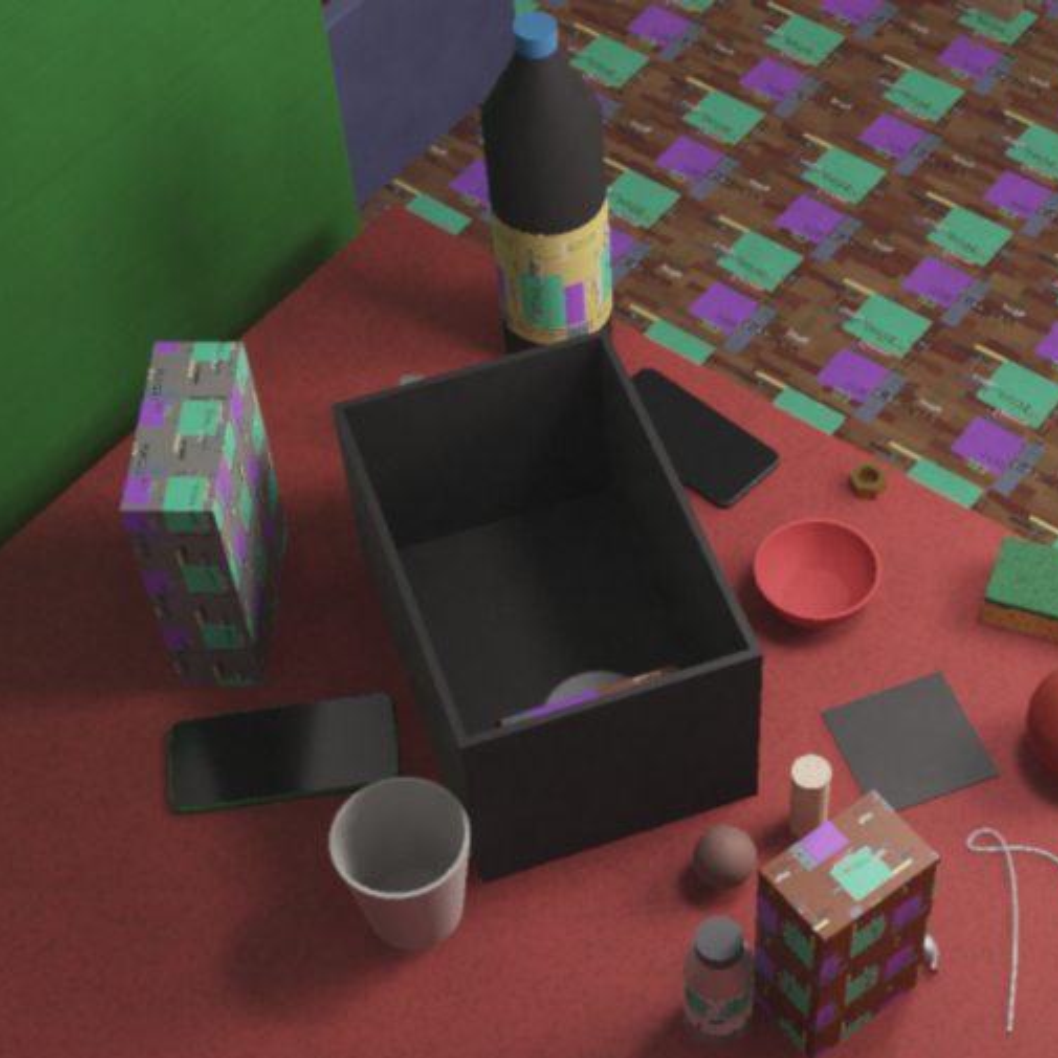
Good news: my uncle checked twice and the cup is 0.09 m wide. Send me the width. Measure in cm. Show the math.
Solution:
Physical size: about 9.0 cm, as given
No estimate is needed, so the answer is 9.0 cm.
